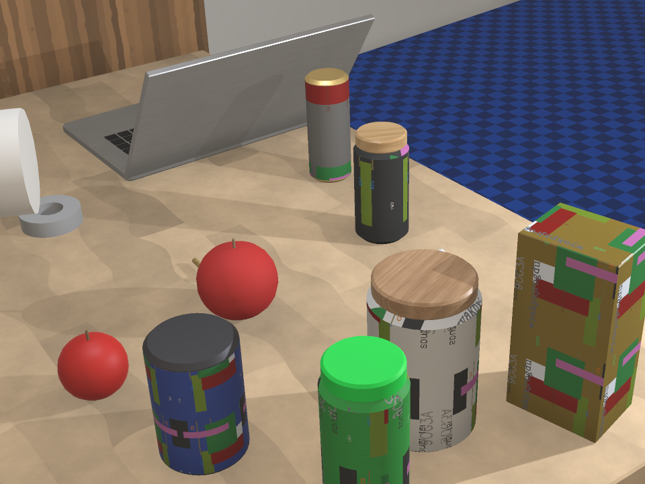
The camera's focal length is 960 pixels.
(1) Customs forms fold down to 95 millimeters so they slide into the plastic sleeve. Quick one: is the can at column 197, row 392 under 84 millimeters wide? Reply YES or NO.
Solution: YES.
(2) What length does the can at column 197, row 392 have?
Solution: Roughly 126 millimeters.
